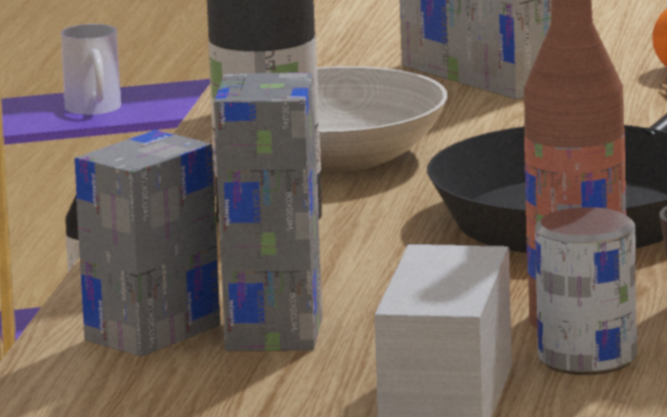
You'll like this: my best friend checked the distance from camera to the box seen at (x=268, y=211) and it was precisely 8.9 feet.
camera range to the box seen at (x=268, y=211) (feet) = 8.9
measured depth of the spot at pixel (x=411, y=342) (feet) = 8.4
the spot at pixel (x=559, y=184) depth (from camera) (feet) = 8.9
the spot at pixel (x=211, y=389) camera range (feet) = 8.8
